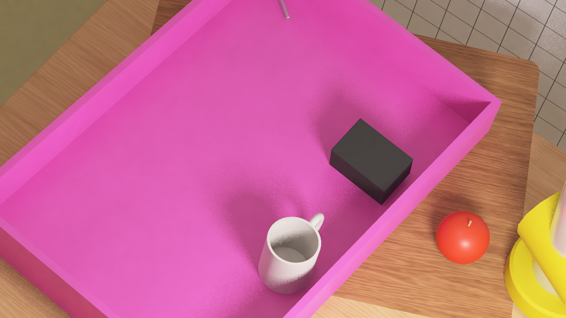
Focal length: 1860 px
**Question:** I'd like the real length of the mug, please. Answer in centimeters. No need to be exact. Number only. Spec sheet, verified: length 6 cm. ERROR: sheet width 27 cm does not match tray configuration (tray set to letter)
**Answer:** 6

